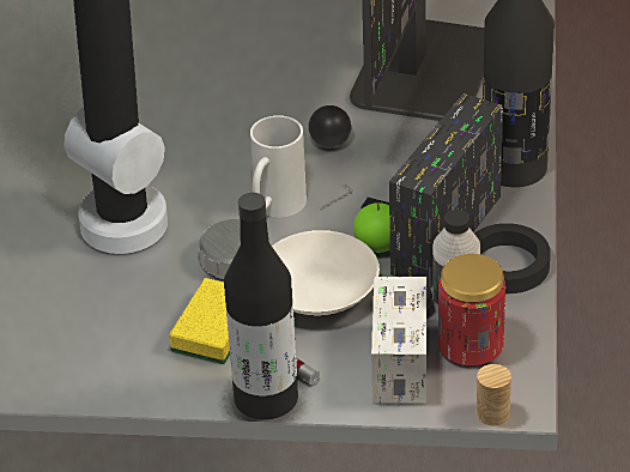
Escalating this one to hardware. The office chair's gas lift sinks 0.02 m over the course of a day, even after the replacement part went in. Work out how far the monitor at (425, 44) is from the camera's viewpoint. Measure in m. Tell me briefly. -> Maybe 2.9 m.
